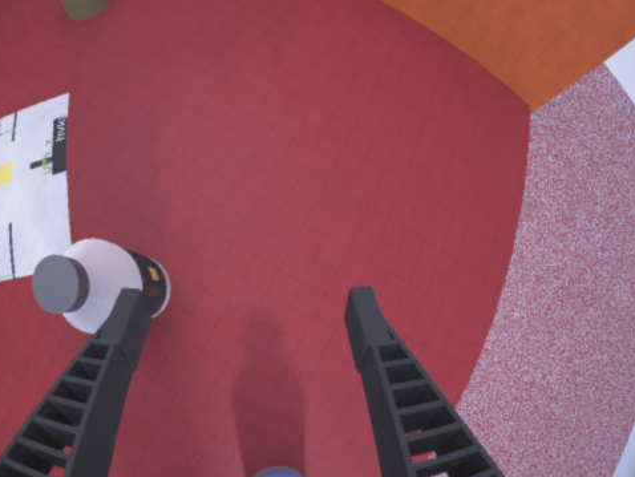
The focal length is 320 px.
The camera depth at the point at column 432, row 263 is 34cm.
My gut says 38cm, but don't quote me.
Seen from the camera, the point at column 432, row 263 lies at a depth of 34cm.
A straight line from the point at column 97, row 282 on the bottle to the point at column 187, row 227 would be 15cm long.
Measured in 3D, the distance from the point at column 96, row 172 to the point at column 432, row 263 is 37cm.
